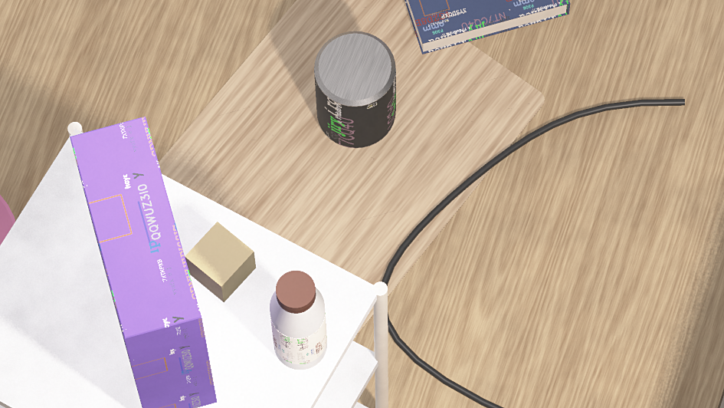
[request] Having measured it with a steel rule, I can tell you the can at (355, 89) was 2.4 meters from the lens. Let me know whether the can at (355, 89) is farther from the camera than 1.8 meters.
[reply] Yes
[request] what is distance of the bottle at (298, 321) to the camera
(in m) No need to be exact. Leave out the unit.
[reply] 2
